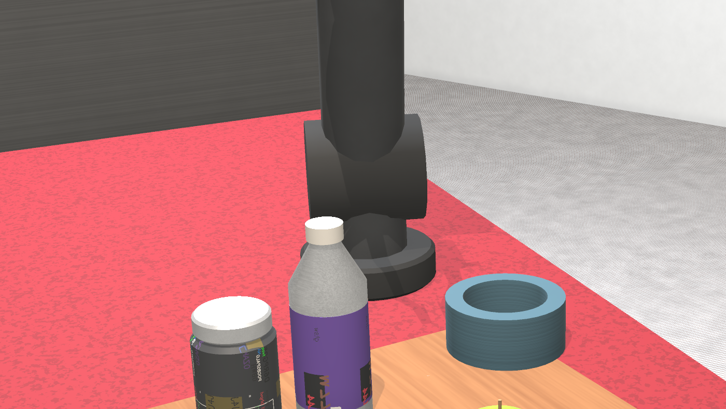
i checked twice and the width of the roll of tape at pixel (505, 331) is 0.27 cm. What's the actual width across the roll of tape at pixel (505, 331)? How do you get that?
0.27 cm can't be right, so I'll go by the picture.
Distance ≈ 112.8 cm
Opposite edges: (445, 322), (565, 322)
Apparent span = 565 − 445 = 120 px
Focal length ≈ 1270 px
Real span = distance × apparent span ÷ focal length = 112.8 × 120 ÷ 1270 = 10.7 cm
